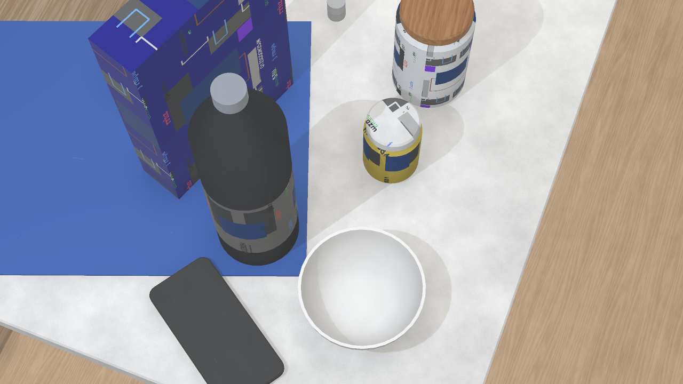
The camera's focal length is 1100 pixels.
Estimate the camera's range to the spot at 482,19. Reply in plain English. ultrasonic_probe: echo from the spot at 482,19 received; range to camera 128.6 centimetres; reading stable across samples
The spot at 482,19 sits 128.6 centimetres from the camera.

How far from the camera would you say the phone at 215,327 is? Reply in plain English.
The depth of the phone at 215,327 is 113.2 centimetres.

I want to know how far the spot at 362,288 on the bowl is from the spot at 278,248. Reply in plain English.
The Euclidean distance from the spot at 362,288 on the bowl to the spot at 278,248 measures 9.8 centimetres.

